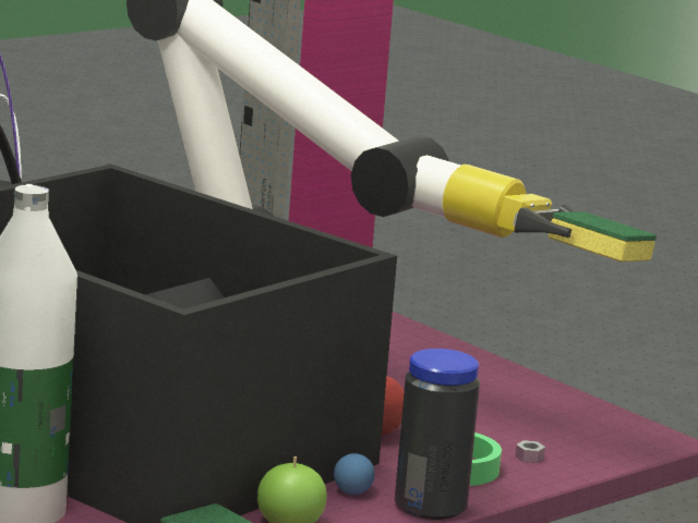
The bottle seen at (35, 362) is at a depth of 2.21 meters.
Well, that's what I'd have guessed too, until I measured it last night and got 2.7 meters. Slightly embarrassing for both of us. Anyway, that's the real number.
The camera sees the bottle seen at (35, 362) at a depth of 2.7 meters.
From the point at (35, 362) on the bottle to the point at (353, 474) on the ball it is 0.43 meters.
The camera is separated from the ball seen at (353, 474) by 2.9 meters.
